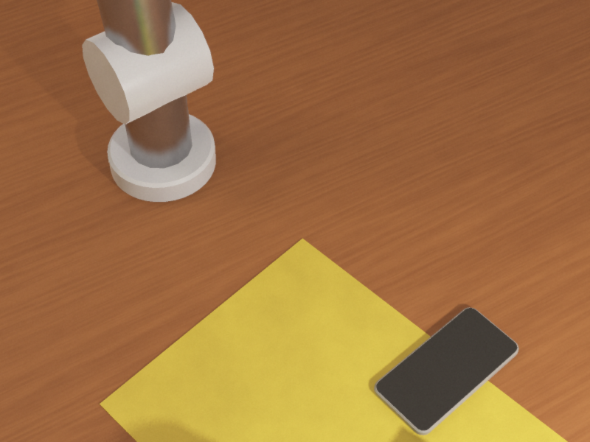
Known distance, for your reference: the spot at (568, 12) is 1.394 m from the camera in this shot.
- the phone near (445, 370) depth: 0.997 m
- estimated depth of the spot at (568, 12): 1.394 m
